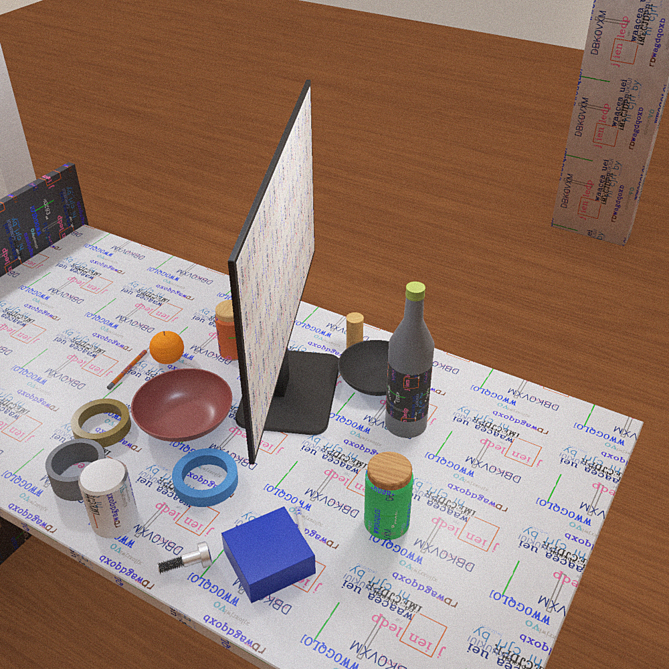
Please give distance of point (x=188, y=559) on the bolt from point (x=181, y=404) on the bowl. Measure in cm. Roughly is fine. 36 centimetres
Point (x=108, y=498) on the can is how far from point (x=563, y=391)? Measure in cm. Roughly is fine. 182 centimetres
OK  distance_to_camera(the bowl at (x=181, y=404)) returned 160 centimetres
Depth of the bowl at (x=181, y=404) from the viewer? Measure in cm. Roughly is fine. 160 centimetres
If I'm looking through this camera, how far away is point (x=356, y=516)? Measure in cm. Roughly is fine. 138 centimetres
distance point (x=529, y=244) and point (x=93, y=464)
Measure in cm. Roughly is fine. 270 centimetres
